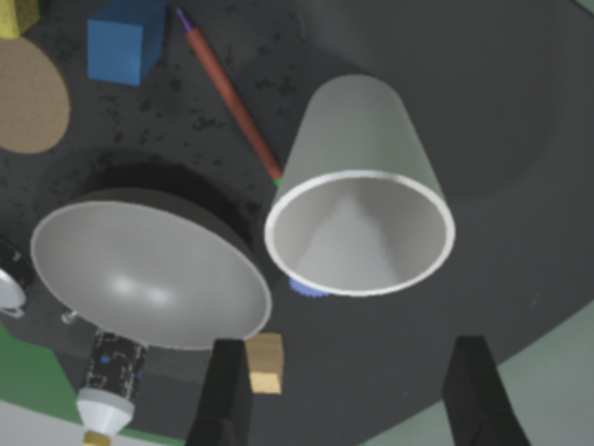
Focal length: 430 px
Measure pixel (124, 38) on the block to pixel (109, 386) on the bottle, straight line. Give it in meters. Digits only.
0.348
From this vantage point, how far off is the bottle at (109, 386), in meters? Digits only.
0.389
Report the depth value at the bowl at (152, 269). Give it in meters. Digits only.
0.351
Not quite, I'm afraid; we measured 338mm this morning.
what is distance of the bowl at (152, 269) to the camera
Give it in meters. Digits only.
0.338
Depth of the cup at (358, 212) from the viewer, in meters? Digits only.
0.217
